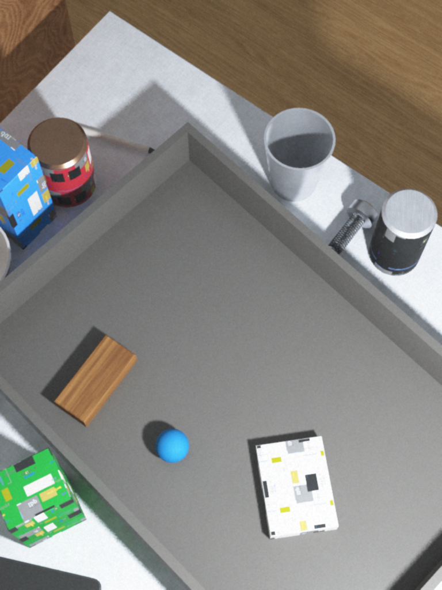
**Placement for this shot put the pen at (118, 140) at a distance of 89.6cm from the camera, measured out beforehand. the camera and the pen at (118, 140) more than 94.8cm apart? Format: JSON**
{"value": false}

